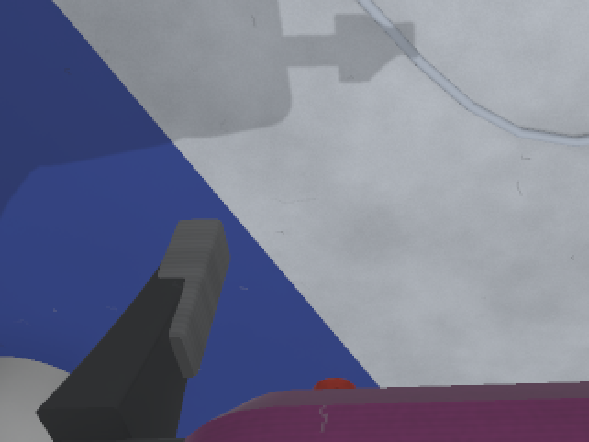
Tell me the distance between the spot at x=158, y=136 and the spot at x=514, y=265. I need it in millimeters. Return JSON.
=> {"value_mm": 166}
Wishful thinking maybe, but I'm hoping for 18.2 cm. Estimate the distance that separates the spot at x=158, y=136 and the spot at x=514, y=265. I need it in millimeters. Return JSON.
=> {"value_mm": 166}
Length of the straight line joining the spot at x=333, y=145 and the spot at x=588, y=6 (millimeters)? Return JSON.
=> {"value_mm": 109}
